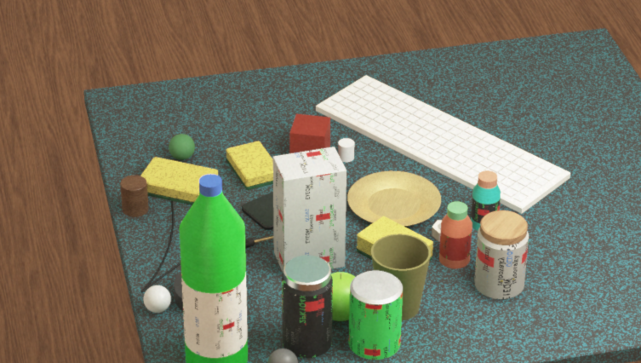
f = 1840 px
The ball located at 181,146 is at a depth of 2.97 m.
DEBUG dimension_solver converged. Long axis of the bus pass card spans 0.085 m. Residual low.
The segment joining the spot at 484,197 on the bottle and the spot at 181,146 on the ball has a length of 0.51 m.
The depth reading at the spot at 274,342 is 2.64 m.
